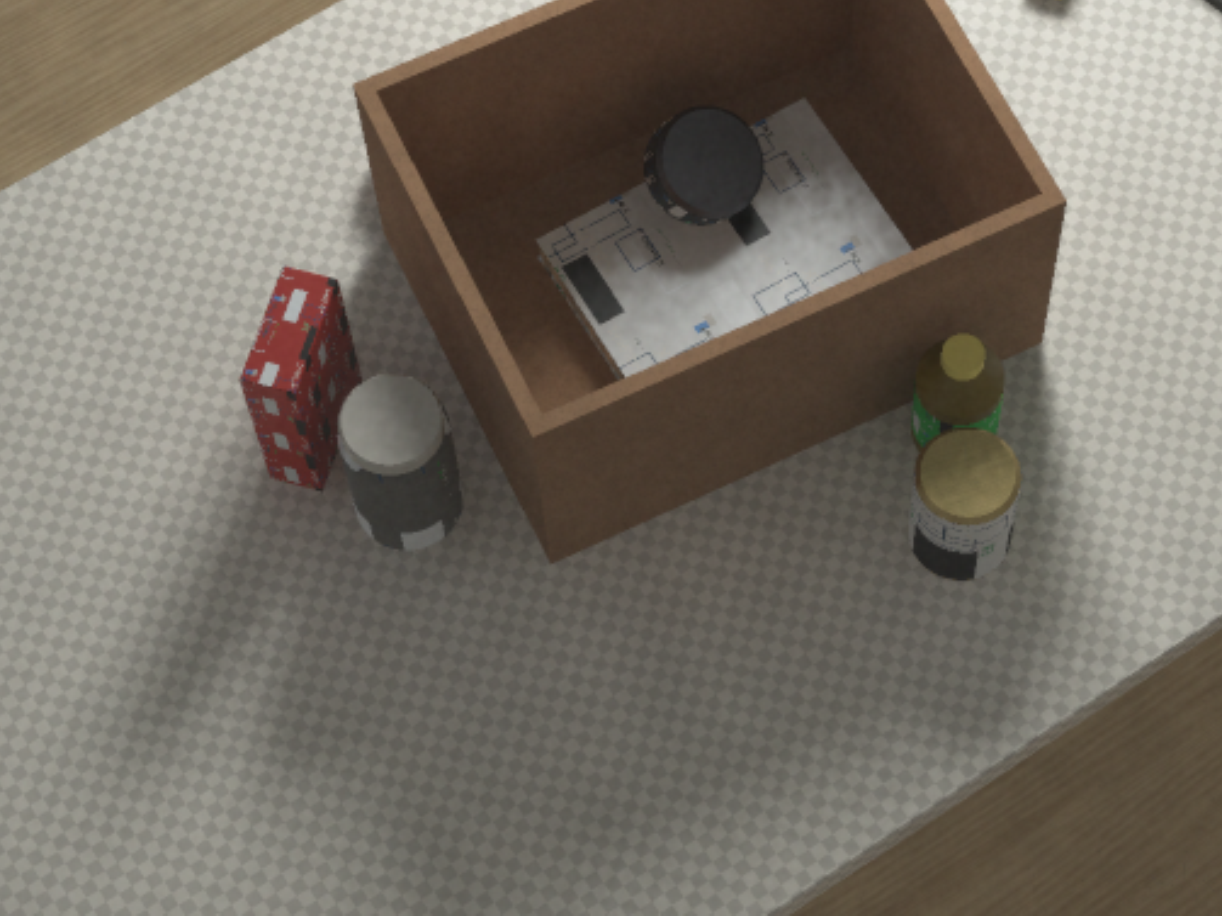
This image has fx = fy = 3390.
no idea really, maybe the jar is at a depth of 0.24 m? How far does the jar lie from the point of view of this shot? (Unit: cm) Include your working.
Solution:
Real size ≈ 7.5 cm
Edge pixels: (346, 472), (453, 451)
Size in the image = sqrt((453 - 346)^2 + (472 - 451)^2) = 109 px
Depth = focal length * real size / size in the image = 3390 * 7.5 / 109 = 233.3 cm
